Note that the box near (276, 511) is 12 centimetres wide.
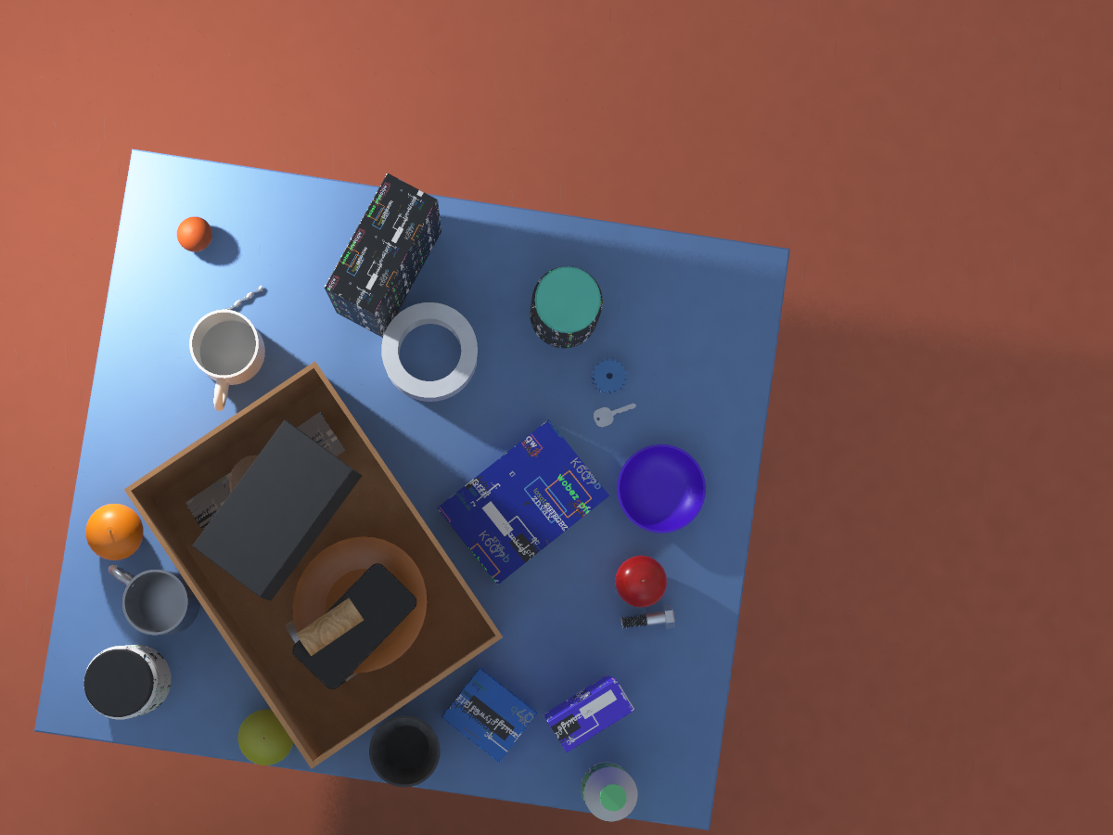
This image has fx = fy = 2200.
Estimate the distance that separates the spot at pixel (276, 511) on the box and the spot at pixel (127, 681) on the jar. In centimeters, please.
about 29 centimetres
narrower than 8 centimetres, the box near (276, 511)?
nope
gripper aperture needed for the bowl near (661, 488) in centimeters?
about 12 centimetres
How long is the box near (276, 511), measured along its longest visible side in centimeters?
about 20 centimetres
